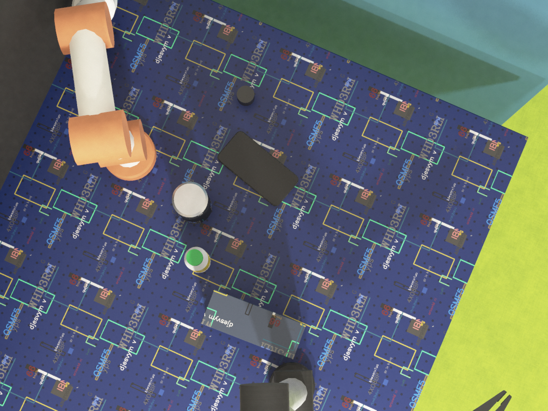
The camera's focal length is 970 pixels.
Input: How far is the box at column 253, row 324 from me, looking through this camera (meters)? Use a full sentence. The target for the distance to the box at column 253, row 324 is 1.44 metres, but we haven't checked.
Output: Relative to the camera, the box at column 253, row 324 sits at a depth of 1.65 metres.
